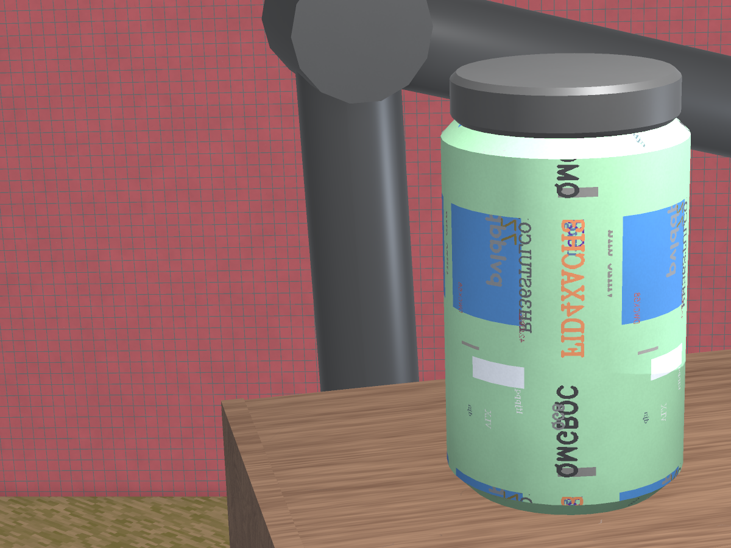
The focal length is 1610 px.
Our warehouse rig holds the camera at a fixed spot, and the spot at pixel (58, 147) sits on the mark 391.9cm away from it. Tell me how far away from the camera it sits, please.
391.9cm
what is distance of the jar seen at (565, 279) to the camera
47.8cm
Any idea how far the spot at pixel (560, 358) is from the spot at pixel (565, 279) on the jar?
2.5cm
